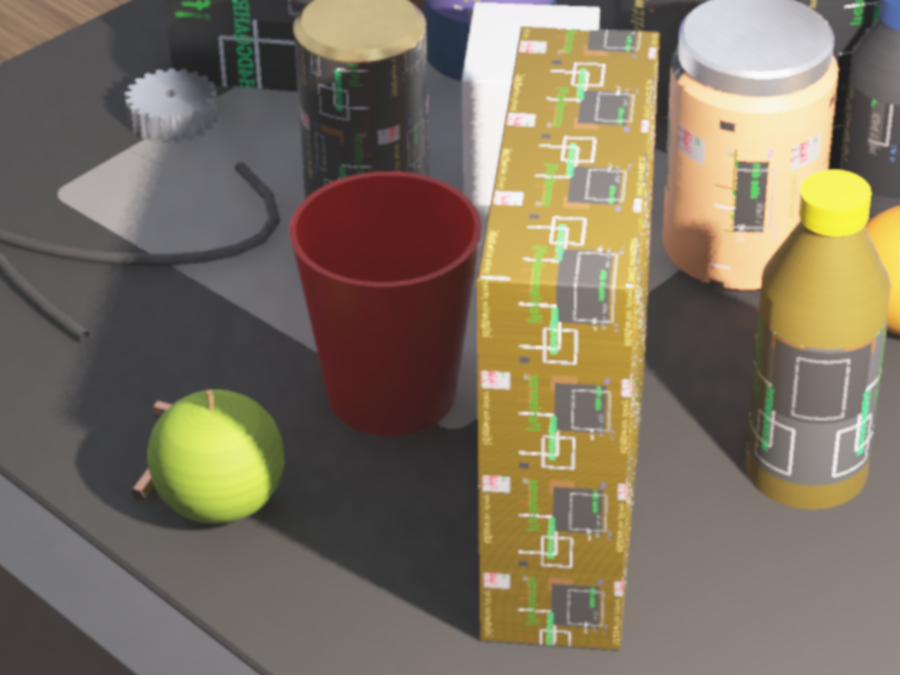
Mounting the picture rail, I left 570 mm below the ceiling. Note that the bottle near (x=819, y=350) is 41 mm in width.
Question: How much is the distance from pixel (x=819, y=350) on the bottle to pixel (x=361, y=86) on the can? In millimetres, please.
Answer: 208 mm

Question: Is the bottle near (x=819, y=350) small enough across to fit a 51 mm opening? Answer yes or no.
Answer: yes

